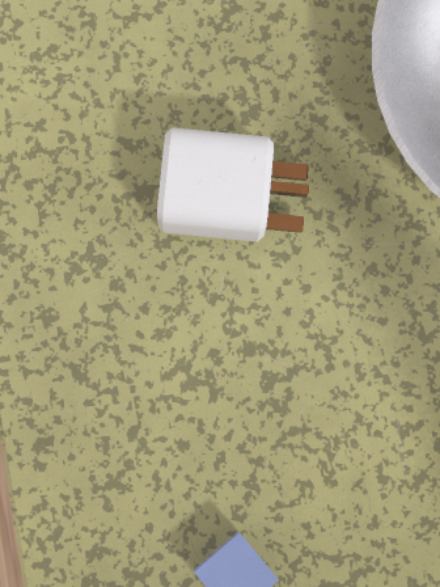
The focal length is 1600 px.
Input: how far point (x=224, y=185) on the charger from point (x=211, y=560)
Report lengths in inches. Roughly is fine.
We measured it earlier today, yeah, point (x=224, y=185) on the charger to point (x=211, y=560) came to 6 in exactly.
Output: 6 in
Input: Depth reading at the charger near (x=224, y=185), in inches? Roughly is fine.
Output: ~26 in
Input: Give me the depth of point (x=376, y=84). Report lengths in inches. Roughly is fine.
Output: ~26 in
